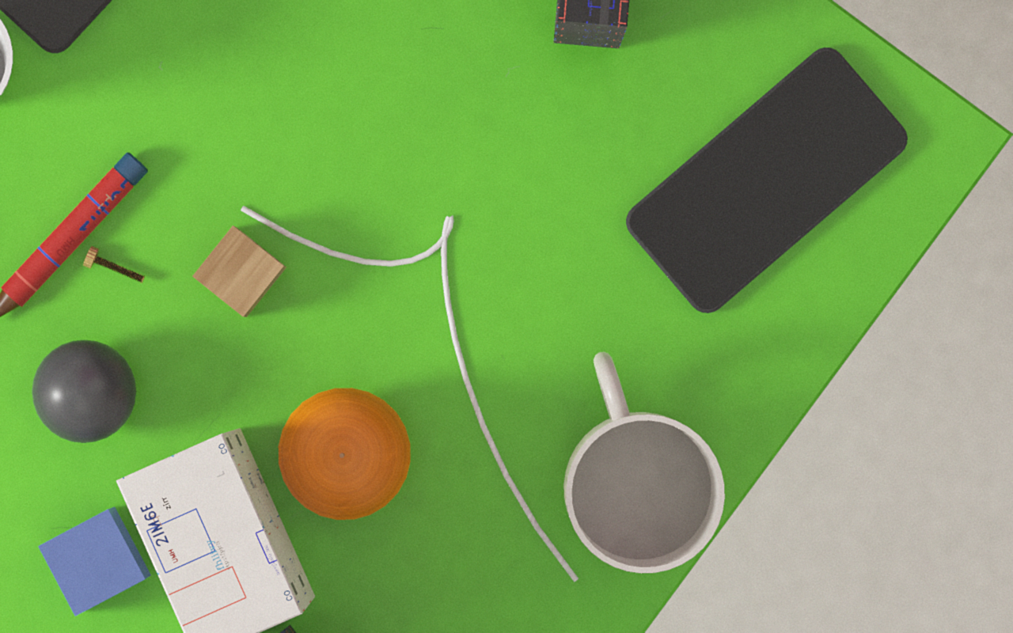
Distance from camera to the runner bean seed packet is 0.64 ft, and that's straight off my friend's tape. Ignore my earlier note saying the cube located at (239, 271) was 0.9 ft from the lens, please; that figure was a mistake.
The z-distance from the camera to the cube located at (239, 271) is 8.4 ft.
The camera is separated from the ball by 8.3 ft.
